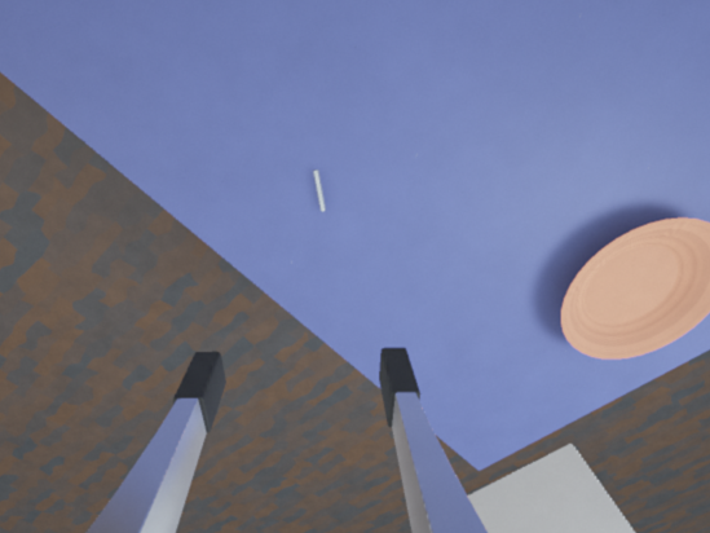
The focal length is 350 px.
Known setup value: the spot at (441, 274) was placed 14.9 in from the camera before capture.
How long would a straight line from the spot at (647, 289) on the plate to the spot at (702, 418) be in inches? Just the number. 63.8
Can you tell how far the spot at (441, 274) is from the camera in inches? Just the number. 14.9
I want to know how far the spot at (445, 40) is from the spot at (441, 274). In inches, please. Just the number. 8.4
